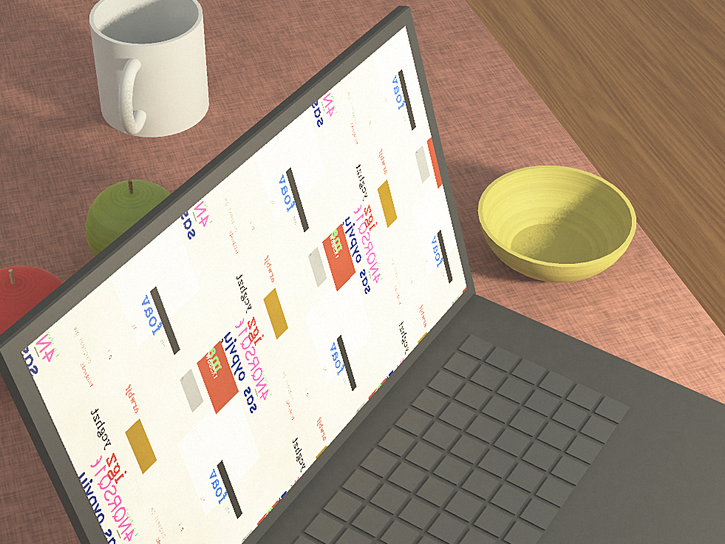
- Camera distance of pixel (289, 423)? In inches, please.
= 30.4
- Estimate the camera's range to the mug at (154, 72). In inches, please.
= 40.1
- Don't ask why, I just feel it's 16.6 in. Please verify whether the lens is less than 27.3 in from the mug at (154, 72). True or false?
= false
